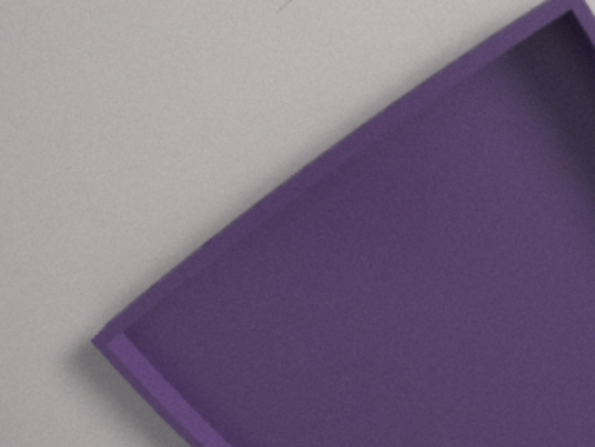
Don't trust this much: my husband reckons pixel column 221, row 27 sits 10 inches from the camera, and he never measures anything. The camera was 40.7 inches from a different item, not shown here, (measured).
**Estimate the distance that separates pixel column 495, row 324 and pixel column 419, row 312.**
around 1.2 inches

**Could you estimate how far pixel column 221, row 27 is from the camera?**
around 7.2 inches

